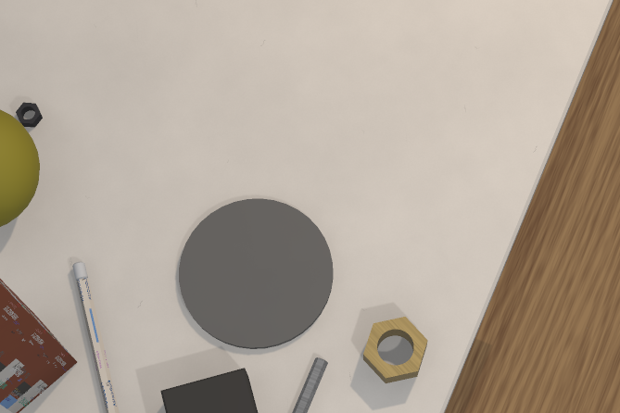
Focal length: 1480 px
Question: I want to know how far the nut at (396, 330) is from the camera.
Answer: Estimated at 831 millimeters.

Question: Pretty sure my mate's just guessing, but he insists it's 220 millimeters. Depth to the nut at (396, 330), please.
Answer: 831 millimeters from the camera.

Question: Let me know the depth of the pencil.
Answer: Approximately 837 millimeters.

